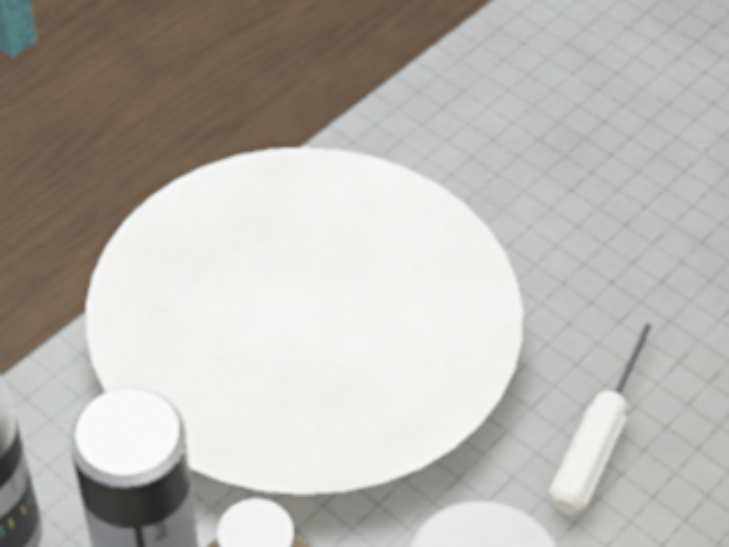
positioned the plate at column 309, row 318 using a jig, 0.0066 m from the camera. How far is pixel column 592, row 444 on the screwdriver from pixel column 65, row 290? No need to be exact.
About 0.97 m
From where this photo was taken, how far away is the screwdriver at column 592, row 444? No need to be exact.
About 0.84 m
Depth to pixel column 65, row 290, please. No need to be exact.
About 1.7 m
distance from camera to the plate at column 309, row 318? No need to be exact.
Roughly 0.91 m. The 0.0066 m figure must have the wrong number or unit.
